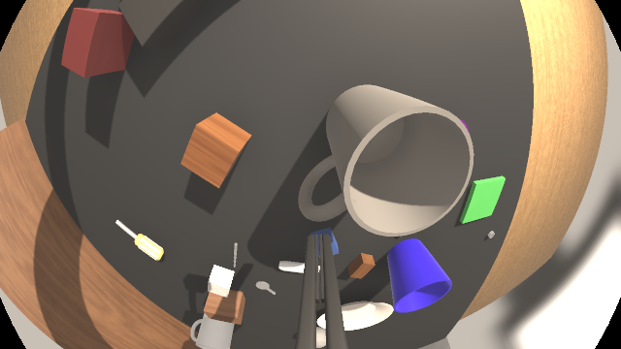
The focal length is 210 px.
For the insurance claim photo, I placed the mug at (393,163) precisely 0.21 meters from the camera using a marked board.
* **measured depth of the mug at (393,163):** 0.21 meters.
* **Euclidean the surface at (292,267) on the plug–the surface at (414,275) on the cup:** 0.188 meters.
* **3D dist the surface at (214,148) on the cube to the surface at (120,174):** 0.23 meters.
